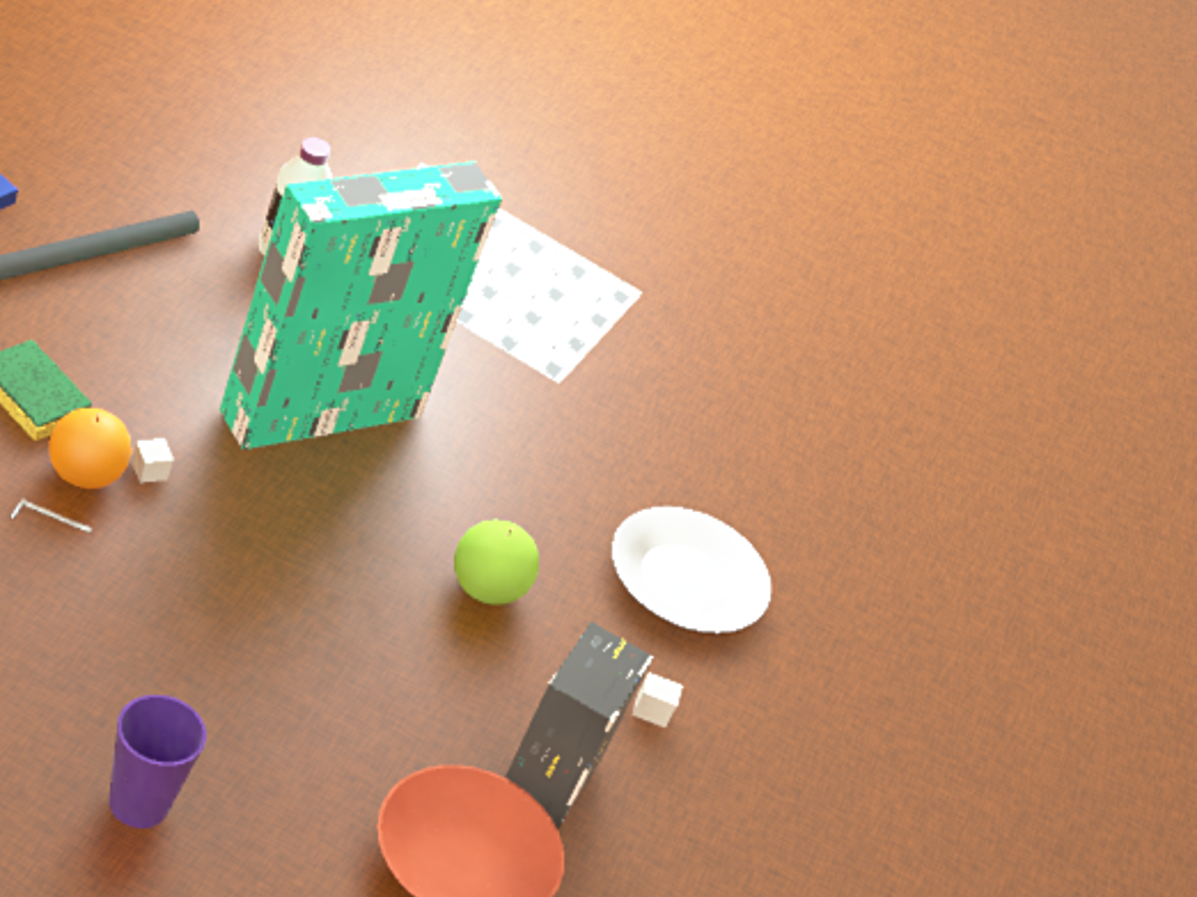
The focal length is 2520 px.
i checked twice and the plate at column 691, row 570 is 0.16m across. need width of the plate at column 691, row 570 0.16m wide.
